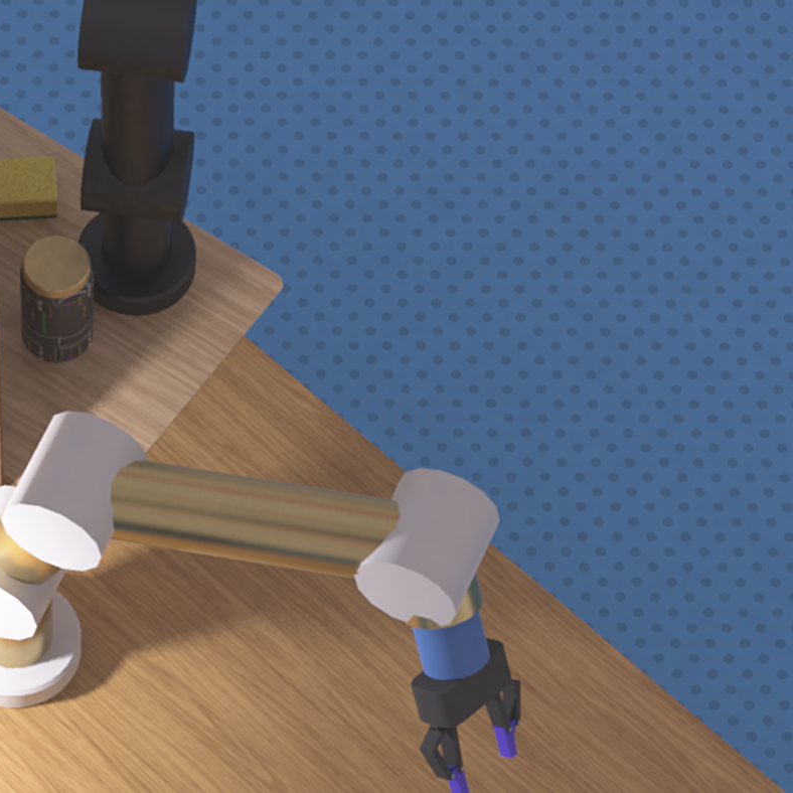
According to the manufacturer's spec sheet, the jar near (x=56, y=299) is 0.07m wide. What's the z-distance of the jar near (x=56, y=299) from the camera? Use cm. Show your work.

Actual span: about 7.0 cm (your figure)
Edge pixels: (20, 299), (93, 299)
Span in pixels = 93 - 20 = 73 px
Focal length: about 5060 px
Depth = focal length * actual span / span in pixels = 5060 * 7.0 / 73 = 485.2 cm
